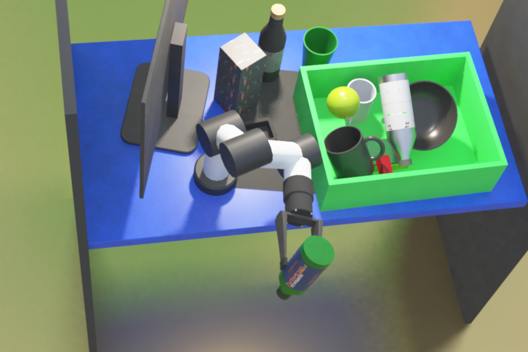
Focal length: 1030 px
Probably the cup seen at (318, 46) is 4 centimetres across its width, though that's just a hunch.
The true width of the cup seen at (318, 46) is 8 centimetres.
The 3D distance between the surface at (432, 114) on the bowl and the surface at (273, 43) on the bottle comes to 40 centimetres.
